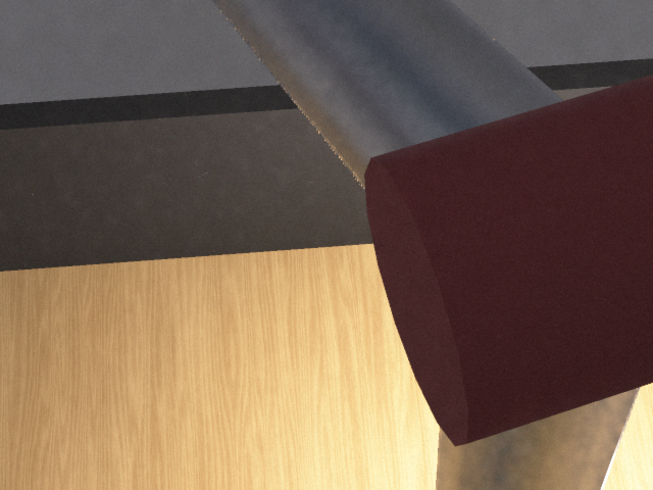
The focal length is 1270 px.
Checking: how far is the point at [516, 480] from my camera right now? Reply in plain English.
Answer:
It's about 395 mm away.
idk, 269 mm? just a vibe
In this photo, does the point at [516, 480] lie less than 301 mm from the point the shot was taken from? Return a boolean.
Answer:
False
